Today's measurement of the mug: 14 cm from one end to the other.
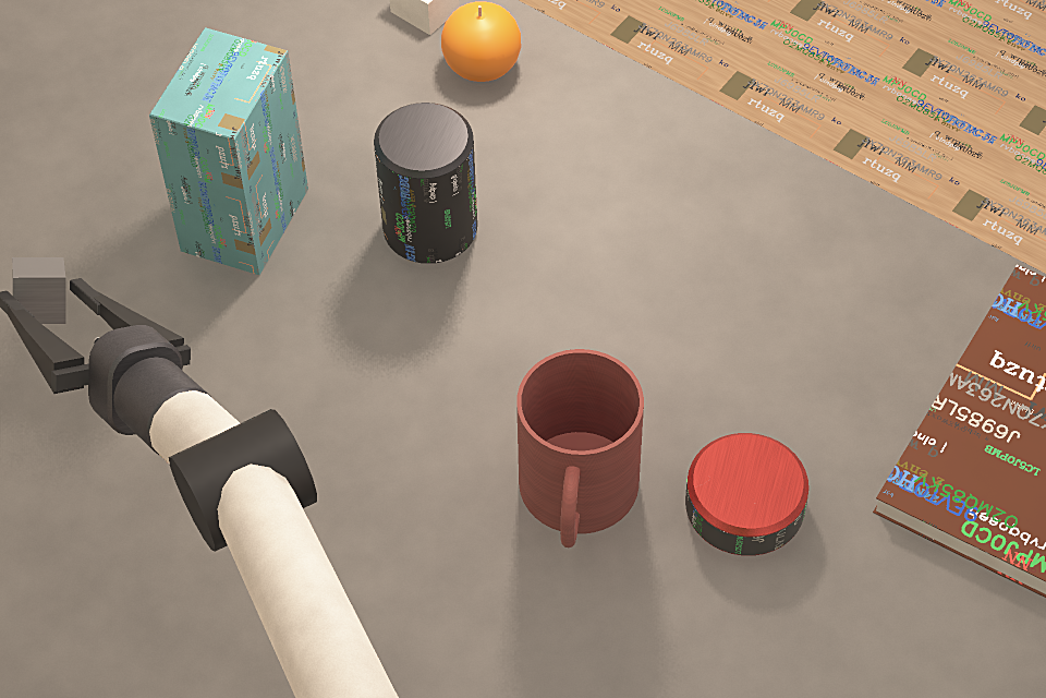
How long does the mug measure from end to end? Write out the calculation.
True span = 14.0 cm (given)
So the length is 14.0 cm.
